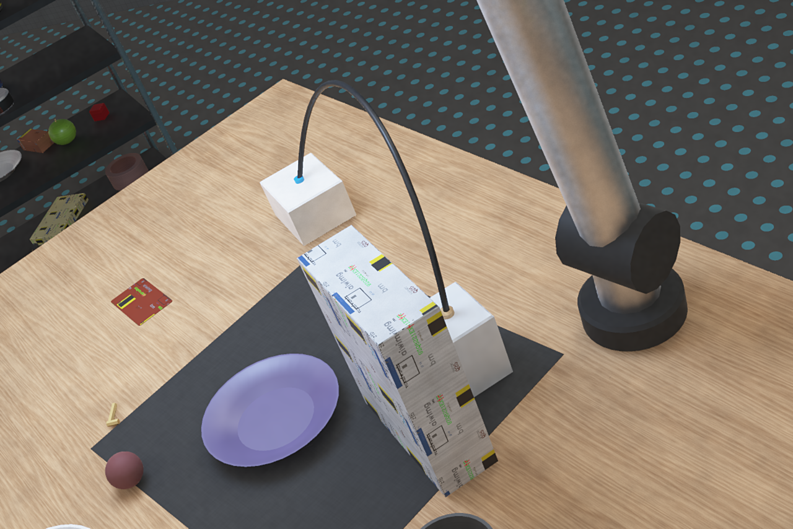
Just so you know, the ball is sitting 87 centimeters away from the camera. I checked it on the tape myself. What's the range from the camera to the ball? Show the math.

Depth = 87.0 cm (as stated)
There's nothing to calculate: the depth is 87.0 cm.
